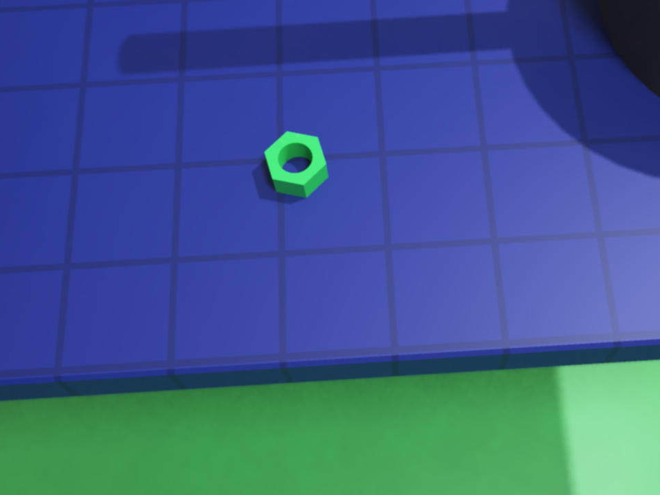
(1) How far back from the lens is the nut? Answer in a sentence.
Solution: I'd estimate 43 cm.
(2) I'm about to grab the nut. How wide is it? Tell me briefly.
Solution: Approximately 2.5 cm.
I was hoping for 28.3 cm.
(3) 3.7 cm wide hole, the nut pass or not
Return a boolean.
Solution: True
